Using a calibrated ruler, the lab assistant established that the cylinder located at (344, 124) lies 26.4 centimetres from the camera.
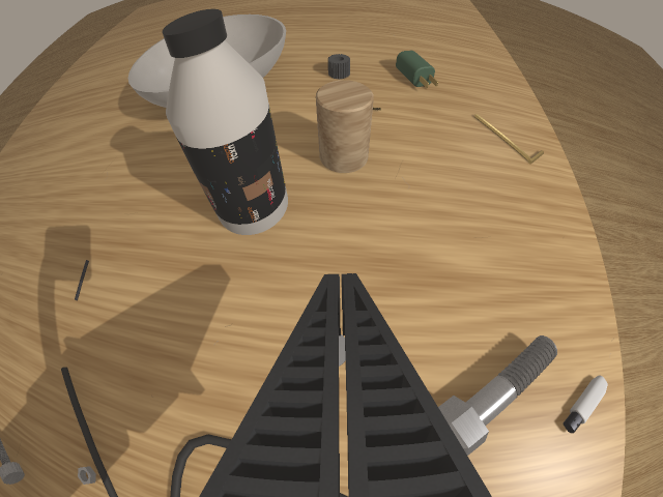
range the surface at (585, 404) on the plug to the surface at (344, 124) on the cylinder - 32.3 centimetres
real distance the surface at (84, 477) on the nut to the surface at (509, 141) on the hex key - 57.8 centimetres
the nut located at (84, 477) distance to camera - 17.3 centimetres
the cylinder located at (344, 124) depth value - 26.4 centimetres
